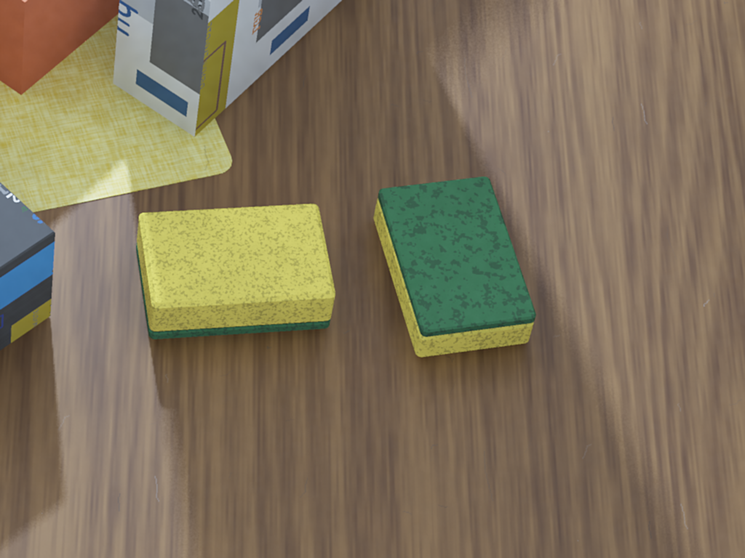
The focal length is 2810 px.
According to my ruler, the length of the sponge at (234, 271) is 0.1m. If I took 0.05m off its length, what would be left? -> 0.05m
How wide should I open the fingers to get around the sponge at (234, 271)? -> ~0.07m
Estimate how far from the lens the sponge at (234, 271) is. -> ~1.48m
